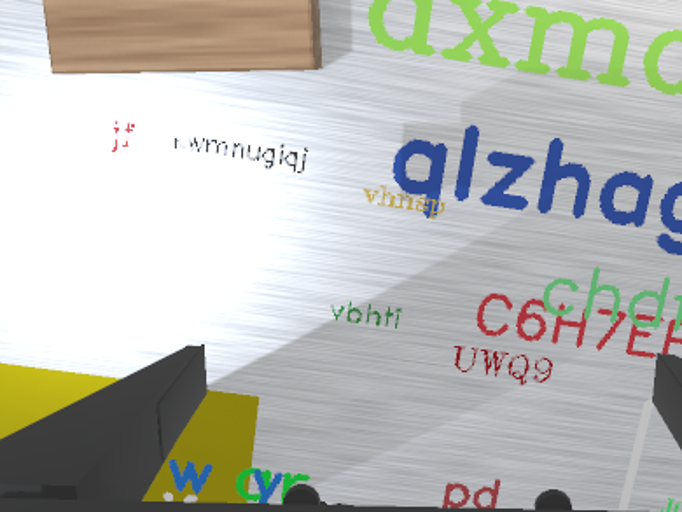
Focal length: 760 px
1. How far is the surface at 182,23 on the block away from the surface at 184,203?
0.068 m
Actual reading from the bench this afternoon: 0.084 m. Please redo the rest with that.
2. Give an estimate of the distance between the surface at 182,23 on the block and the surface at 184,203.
0.084 m
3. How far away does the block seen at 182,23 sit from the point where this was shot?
0.292 m
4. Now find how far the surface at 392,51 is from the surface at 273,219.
0.091 m
